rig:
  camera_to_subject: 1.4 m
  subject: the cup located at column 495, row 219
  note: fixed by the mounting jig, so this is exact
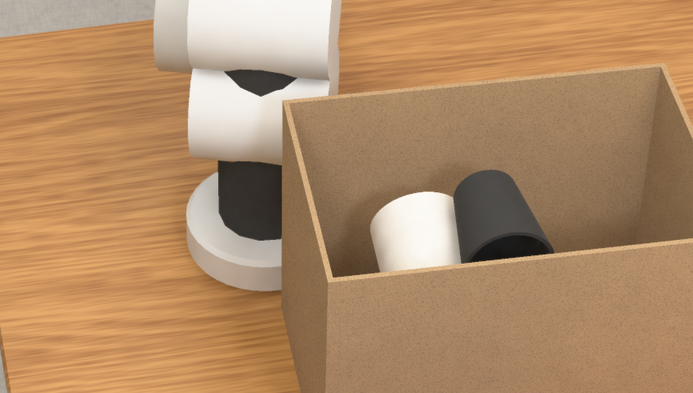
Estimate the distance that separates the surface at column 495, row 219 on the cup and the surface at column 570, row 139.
Straight line: 0.14 m.
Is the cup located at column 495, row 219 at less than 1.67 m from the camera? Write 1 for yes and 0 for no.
1
